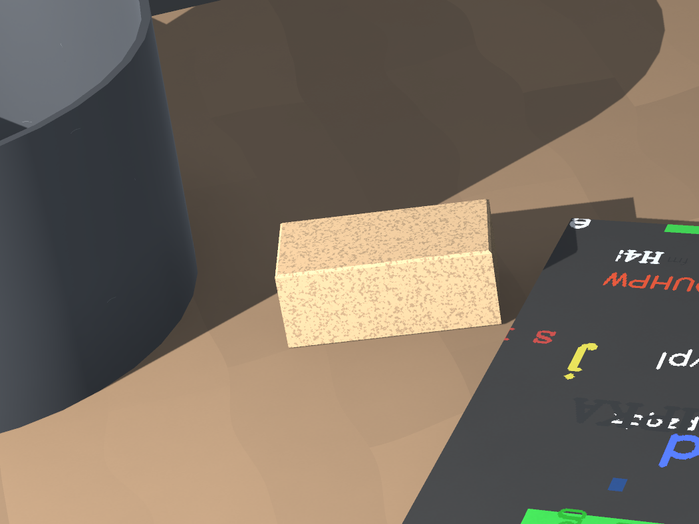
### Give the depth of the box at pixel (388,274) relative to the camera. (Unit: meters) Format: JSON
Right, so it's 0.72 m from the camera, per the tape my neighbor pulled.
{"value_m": 0.72}

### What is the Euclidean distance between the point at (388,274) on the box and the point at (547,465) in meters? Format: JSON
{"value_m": 0.1}

